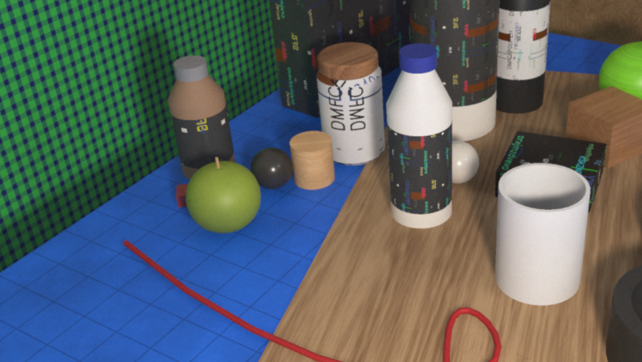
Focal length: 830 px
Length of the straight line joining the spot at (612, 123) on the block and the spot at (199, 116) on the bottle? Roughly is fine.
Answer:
38 cm
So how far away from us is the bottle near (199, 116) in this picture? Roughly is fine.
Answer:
78 cm
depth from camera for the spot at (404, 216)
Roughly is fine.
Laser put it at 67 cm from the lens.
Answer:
67 cm
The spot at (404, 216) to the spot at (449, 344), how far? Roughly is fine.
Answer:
15 cm
